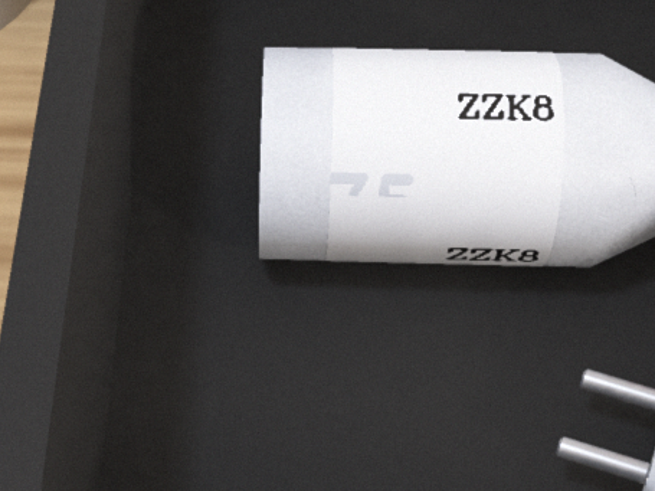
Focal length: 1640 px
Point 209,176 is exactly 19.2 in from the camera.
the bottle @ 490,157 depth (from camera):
16.8 in
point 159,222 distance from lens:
18.7 in
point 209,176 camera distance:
19.2 in
